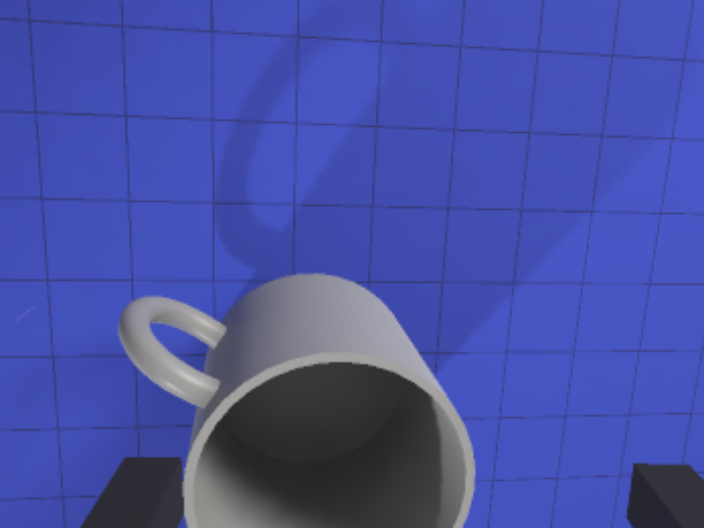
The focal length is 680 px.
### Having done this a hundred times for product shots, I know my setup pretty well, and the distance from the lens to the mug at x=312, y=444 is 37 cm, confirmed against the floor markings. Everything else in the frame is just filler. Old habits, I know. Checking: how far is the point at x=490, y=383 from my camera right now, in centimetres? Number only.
38.2

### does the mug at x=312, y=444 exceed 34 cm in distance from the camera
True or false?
True.

